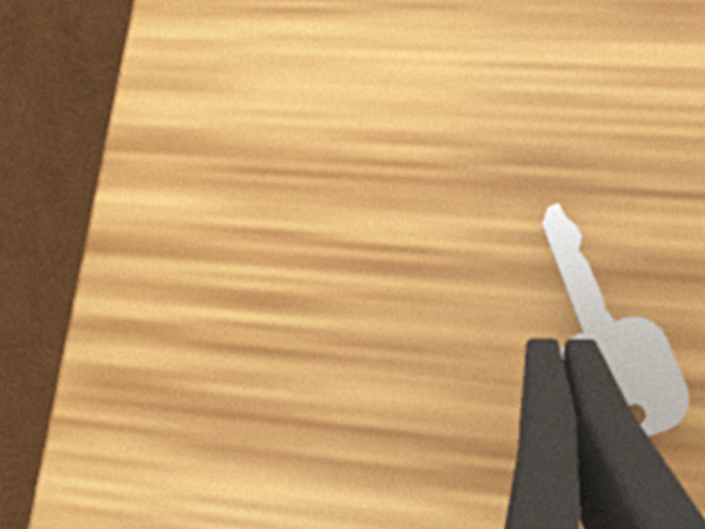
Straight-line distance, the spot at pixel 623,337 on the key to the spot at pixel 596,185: 3.2 cm.
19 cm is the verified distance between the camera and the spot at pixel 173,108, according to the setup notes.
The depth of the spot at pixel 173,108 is 19 cm.
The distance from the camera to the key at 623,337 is 15.4 cm.
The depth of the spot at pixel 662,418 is 14.9 cm.
